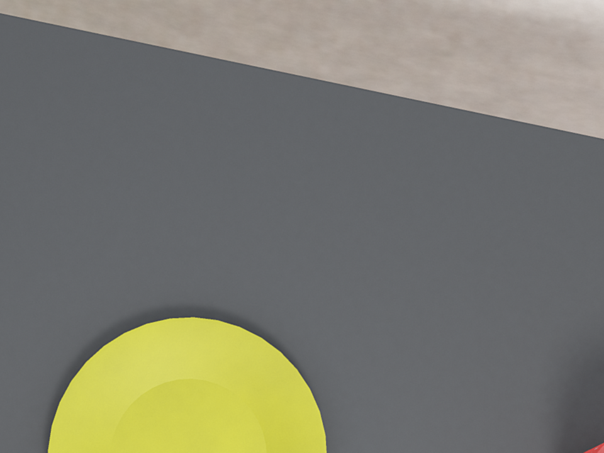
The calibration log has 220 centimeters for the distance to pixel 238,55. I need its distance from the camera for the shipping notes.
220 centimeters.
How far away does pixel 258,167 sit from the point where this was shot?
About 143.2 centimeters.
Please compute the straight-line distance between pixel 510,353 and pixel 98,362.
About 36.5 centimeters.
